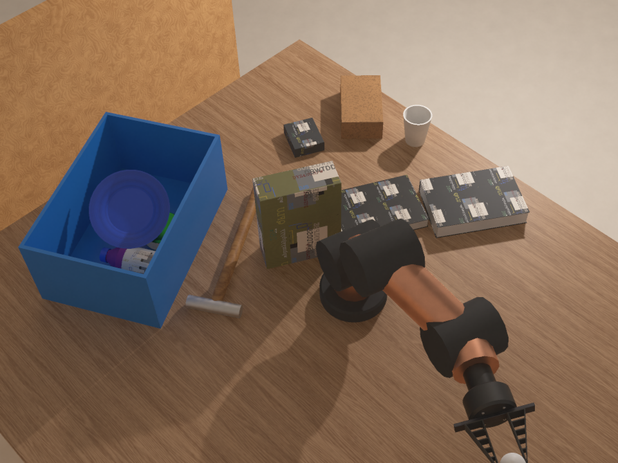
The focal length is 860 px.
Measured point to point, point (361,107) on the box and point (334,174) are 40 cm apart.
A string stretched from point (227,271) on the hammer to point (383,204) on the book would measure 37 cm.
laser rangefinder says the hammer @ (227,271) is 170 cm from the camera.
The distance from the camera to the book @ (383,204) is 180 cm.
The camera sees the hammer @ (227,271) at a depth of 170 cm.
